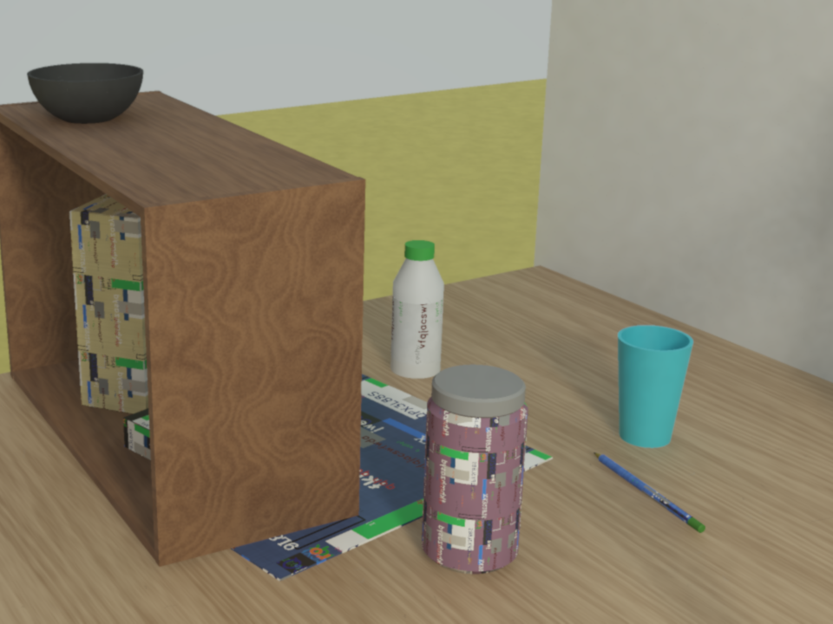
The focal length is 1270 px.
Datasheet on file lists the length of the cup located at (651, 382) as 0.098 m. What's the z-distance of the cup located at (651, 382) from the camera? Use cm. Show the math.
True span = 9.8 cm (your figure)
Edges: (655, 326), (655, 447)
Apparent span = 447 - 326 = 121 px
Depth = focal length * true span / apparent span = 1270 * 9.8 / 121 = 102.9 cm
